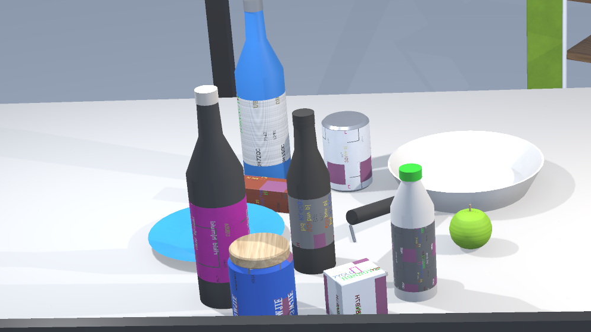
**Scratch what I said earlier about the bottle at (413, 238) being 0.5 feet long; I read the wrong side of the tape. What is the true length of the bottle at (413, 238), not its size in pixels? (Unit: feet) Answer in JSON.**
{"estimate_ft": 0.6}

